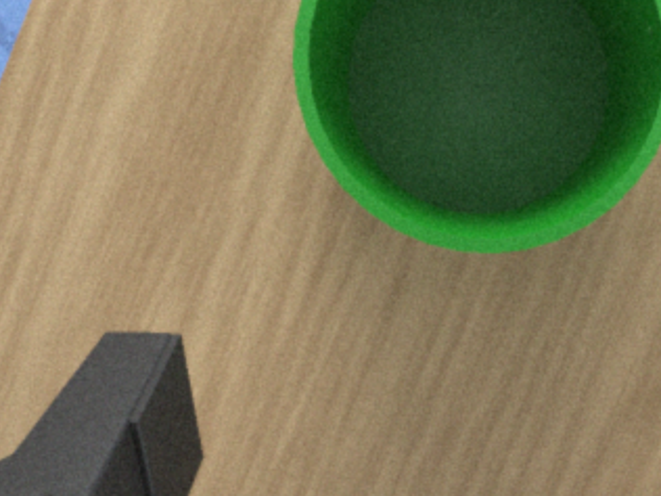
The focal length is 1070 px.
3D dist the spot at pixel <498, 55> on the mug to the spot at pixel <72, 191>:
4.8 inches
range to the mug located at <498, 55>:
11.3 inches
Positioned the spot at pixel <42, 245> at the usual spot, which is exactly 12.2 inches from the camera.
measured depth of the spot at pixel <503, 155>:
11.4 inches
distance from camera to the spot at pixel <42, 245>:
12.2 inches
